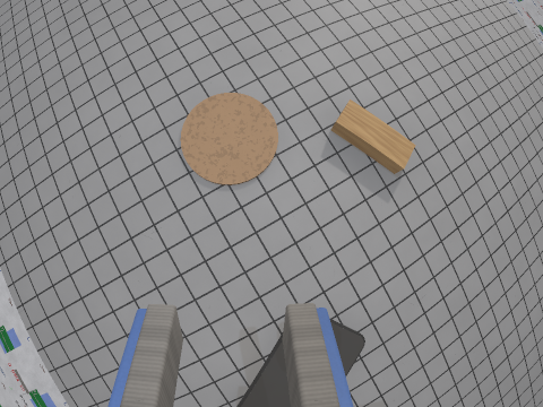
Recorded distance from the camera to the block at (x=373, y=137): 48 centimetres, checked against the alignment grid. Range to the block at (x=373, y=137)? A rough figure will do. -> That's 48 centimetres.
